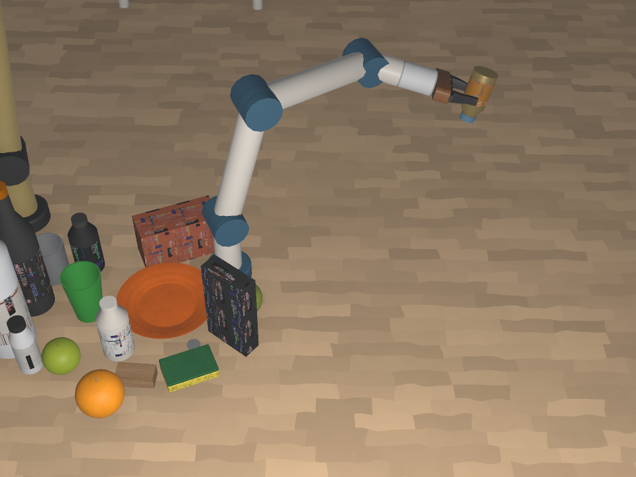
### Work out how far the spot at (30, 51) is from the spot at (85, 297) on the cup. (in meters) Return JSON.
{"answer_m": 0.98}

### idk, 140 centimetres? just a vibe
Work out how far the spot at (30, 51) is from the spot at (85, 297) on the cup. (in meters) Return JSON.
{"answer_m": 0.98}

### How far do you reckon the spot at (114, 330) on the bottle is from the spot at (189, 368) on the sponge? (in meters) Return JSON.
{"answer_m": 0.15}

